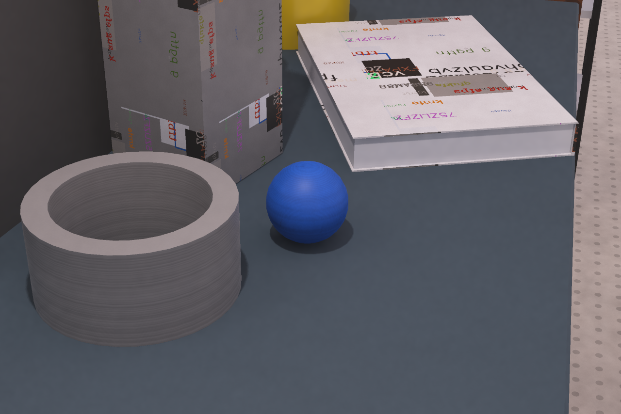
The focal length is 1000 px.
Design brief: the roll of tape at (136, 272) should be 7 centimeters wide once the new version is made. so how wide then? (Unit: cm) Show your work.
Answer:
Depth ≈ 45.6 cm
Edge pixels: (26, 252), (239, 245)
Size in the image = sqrt((239 - 26)^2 + (252 - 245)^2) = 213 px
Physical size = depth * size in the image / focal length = 45.6 * 213 / 1000 = 9.7 cm
